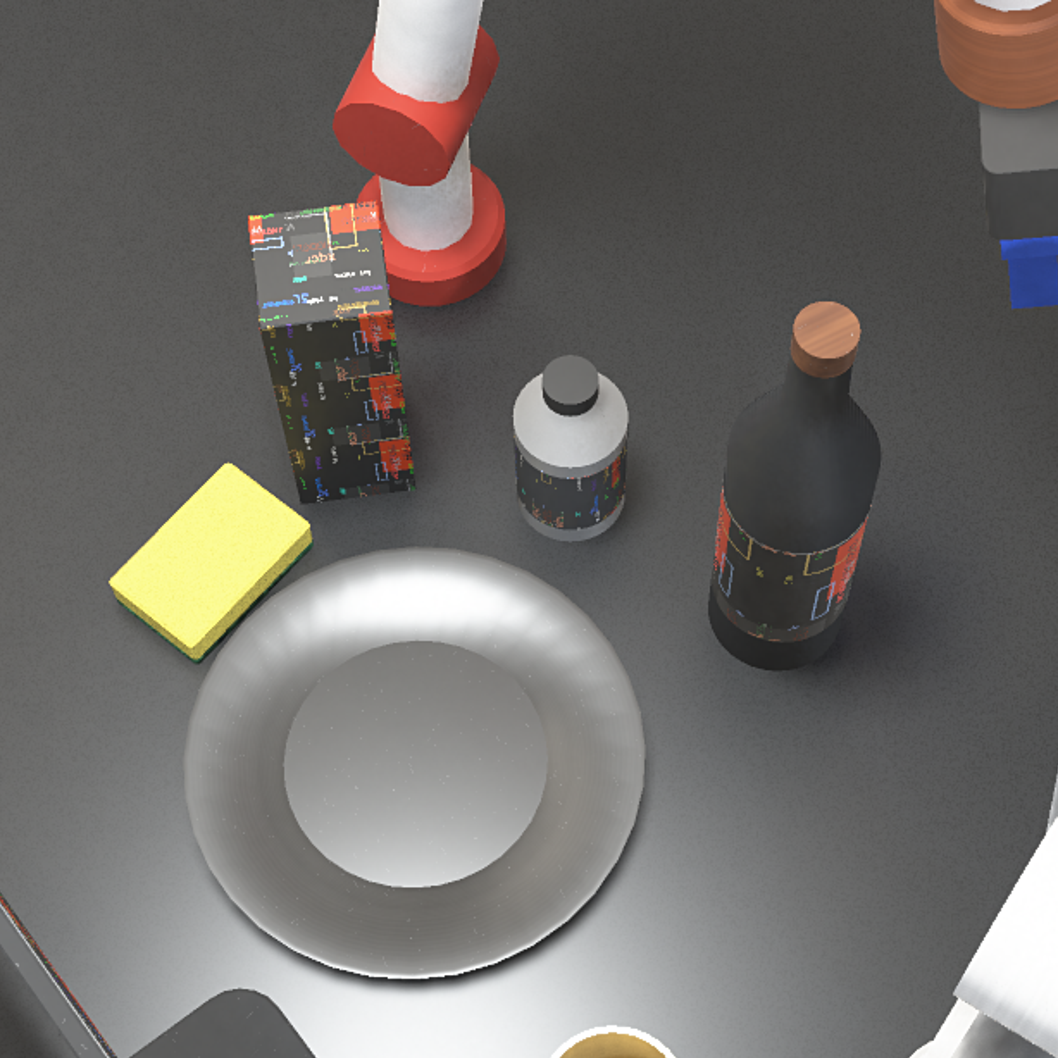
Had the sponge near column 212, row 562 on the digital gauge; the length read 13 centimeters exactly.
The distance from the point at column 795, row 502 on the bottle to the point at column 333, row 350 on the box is 32.6 centimeters.
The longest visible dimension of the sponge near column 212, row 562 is 13 centimeters.
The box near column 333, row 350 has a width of 8.5 centimeters.
